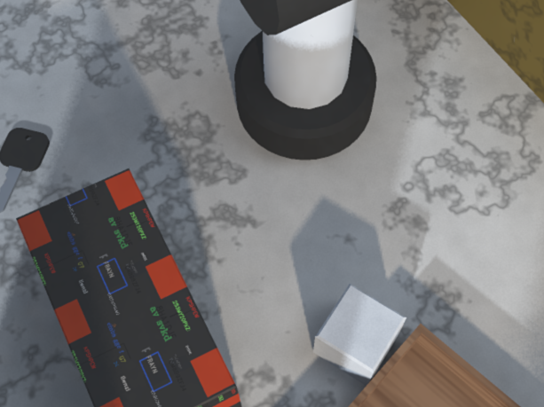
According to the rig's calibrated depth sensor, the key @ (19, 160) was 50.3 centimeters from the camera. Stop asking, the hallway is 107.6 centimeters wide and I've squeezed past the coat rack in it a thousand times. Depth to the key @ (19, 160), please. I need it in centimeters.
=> 50.3 cm
